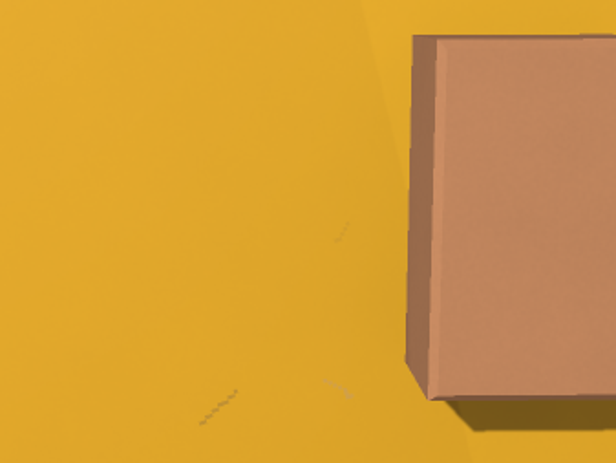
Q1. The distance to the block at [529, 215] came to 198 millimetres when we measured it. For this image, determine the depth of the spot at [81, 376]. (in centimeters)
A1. That's 22.1cm.

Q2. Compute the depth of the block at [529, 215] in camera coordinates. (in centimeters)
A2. No need to estimate: it's 19.8cm.

